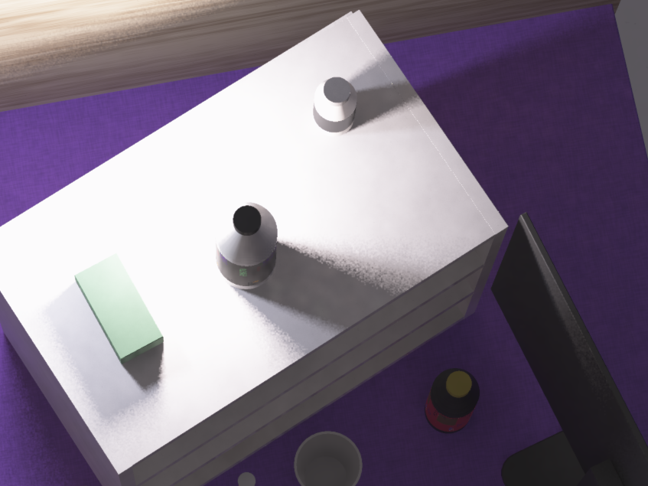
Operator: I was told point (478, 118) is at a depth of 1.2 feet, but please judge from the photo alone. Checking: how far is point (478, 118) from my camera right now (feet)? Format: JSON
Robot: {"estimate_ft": 12}
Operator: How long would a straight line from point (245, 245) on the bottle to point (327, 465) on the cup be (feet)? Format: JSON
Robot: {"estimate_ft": 2}
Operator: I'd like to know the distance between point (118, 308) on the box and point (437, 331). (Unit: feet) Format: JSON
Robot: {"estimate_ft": 2}
